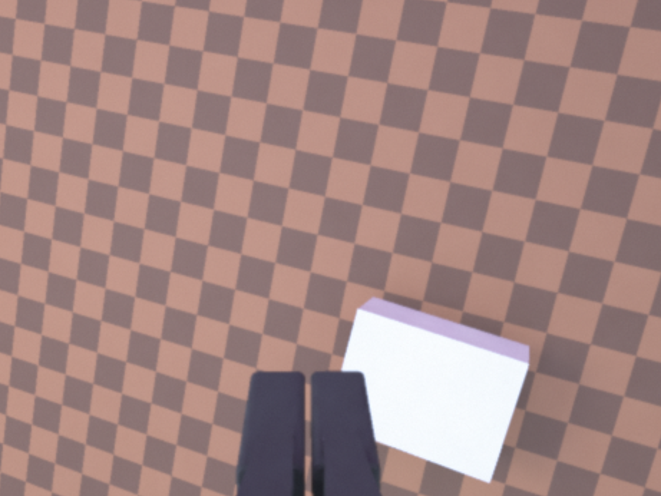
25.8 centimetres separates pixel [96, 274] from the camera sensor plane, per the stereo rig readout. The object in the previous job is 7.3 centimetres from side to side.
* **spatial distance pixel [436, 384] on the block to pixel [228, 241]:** 8.9 centimetres
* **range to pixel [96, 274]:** 25.8 centimetres
